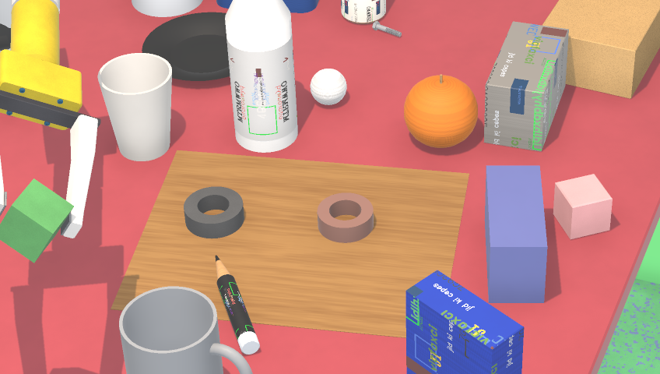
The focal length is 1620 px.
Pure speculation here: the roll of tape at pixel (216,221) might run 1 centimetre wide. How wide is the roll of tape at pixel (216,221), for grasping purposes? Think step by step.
Depth ≈ 160.7 cm
Endpoints: (184, 215), (243, 209)
Span in the image = √((243 − 184)² + (215 − 209)²) = 59 px
Physical span = depth × span in the image ÷ focal length = 160.7 × 59 ÷ 1620 = 5.9 cm
